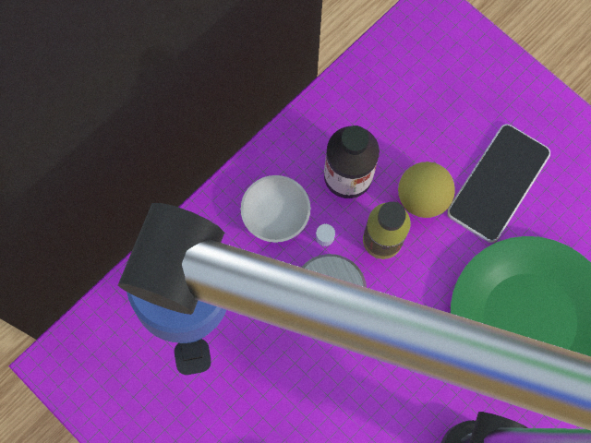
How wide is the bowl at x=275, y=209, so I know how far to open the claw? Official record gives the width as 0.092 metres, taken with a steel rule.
0.092 metres

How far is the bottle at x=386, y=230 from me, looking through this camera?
1.156 metres

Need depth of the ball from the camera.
1.204 metres

